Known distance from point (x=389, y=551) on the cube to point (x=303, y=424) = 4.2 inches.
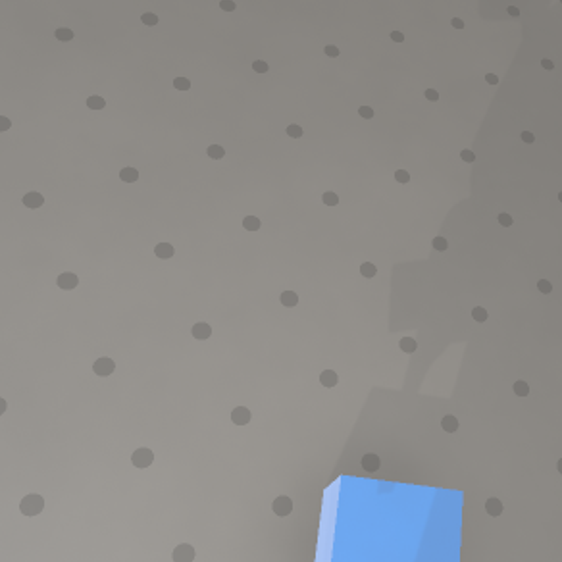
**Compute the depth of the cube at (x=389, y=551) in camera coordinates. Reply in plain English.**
10 inches from the camera.

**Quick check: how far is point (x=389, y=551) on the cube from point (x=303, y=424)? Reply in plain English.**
4.2 inches

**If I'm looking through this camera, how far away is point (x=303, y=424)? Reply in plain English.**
It's 13.6 inches away.

